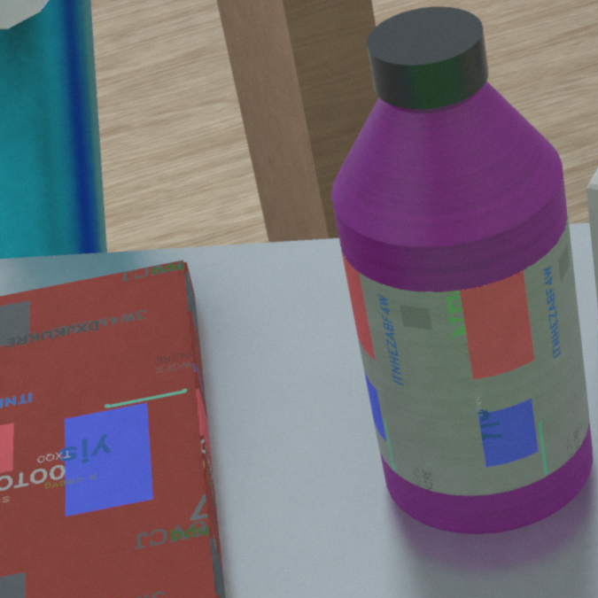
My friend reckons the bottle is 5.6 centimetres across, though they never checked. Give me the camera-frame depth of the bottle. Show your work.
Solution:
True size: about 6.1 cm
Edge pixels: (347, 283), (572, 257)
Size in pixels = sqrt((572 - 347)^2 + (283 - 257)^2) = 226 px
Focal length: about 2000 px
Distance from the camera = focal length * true size / size in pixels = 2000 * 6.1 / 226 = 54.0 cm
